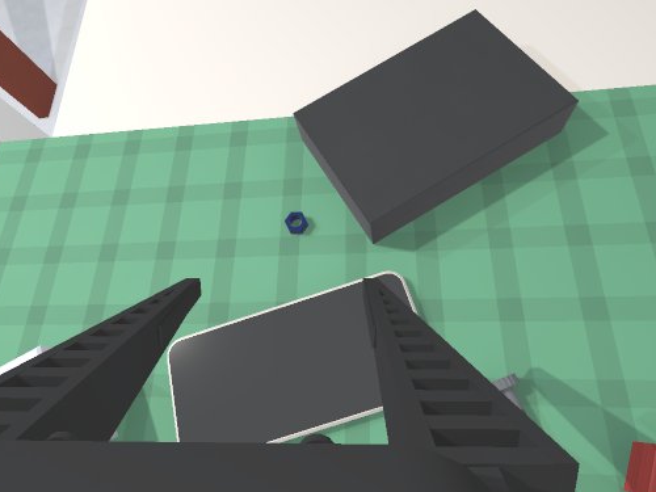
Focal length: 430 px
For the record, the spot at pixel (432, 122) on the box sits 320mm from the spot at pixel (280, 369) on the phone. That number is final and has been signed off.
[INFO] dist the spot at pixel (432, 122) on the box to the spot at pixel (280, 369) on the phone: 320mm
